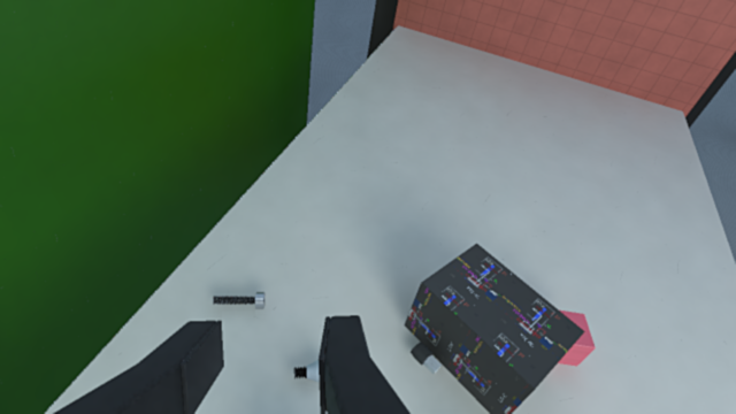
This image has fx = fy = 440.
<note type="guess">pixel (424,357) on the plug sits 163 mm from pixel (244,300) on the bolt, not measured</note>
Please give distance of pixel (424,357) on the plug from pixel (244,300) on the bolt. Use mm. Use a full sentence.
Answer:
The direct distance between pixel (424,357) on the plug and pixel (244,300) on the bolt works out to 205 mm.
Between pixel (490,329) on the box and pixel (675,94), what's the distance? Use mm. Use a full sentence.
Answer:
A straight line from pixel (490,329) on the box to pixel (675,94) would be 913 mm long.
